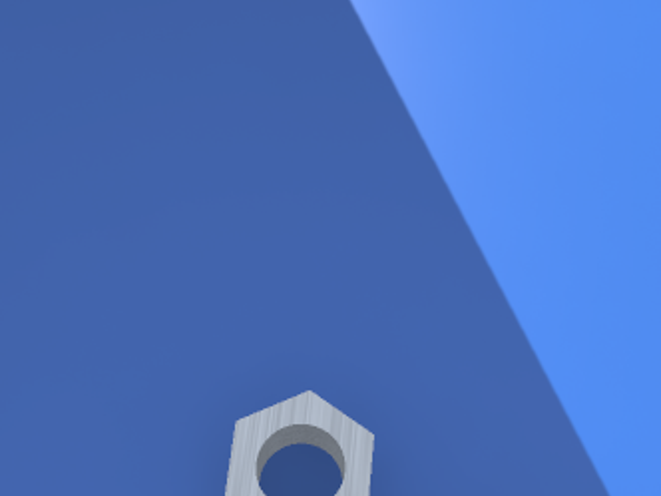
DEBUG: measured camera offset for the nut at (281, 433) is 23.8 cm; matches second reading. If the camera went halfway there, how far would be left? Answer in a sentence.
That comes to 11.9 cm.
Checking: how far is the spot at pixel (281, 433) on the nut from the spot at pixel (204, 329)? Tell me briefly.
Straight line: 4.4 cm.
